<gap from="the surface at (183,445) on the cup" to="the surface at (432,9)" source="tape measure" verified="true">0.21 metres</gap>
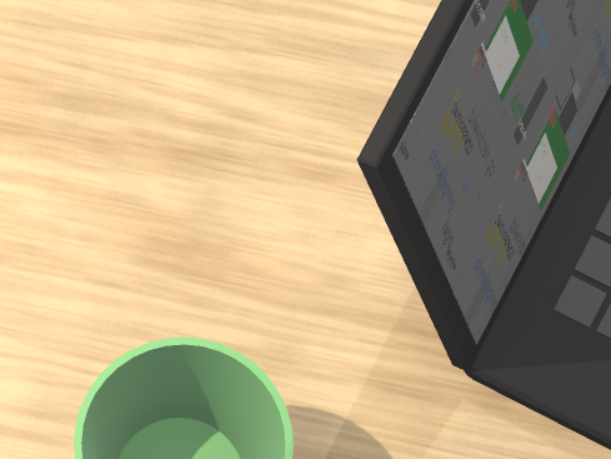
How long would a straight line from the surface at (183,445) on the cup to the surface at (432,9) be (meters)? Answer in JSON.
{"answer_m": 0.21}

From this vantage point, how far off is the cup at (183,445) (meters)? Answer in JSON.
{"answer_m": 1.35}

